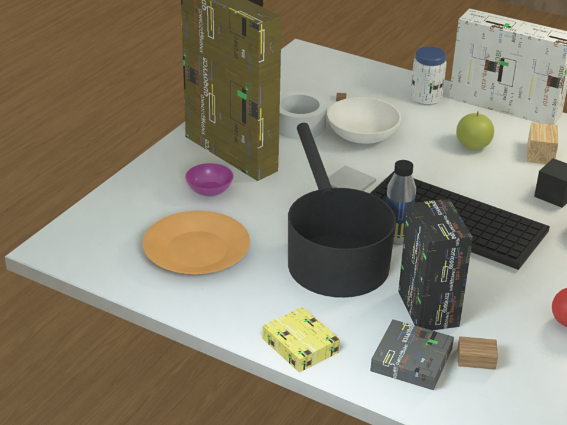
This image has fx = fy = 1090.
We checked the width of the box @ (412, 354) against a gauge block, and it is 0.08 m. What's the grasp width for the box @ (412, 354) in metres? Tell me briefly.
0.08 m wide.
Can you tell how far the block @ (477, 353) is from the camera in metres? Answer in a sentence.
The depth is 1.28 m.
